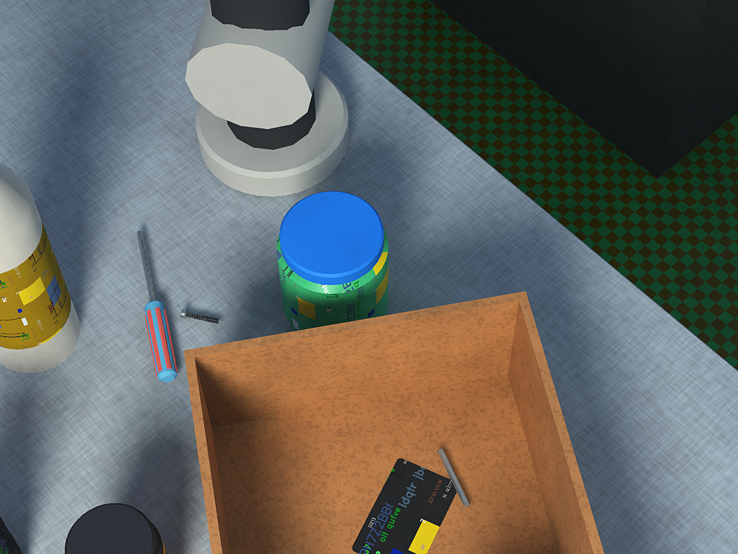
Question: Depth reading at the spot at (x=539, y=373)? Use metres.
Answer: ~1.001m

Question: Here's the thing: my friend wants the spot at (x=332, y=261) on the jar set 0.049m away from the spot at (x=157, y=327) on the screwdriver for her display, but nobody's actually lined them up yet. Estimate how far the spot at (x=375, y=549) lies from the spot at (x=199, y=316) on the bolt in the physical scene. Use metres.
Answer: ~0.254m

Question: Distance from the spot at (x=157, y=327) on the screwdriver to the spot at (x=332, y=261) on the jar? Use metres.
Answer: ~0.175m

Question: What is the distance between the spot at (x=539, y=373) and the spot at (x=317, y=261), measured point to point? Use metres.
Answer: ~0.195m

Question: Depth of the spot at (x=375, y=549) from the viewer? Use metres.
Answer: ~1.048m

